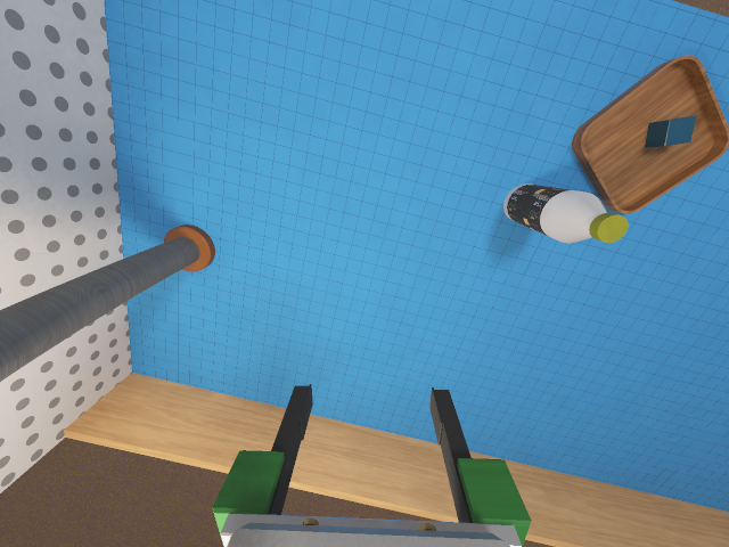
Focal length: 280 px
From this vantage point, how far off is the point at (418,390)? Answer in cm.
Approximately 65.4 cm.
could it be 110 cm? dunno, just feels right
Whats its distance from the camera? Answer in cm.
Approximately 65.4 cm.
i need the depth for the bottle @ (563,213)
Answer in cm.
Approximately 34.4 cm.
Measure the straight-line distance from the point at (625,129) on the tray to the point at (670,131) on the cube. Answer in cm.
Approximately 5.1 cm.
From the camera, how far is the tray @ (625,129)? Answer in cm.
Approximately 44 cm.
